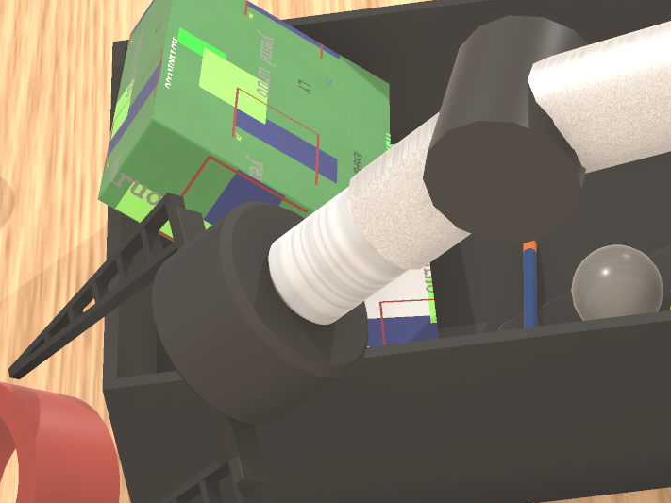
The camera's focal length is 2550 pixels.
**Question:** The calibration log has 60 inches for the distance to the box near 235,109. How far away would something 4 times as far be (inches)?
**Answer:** 240 inches

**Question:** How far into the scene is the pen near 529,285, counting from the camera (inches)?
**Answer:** roughly 64.4 inches

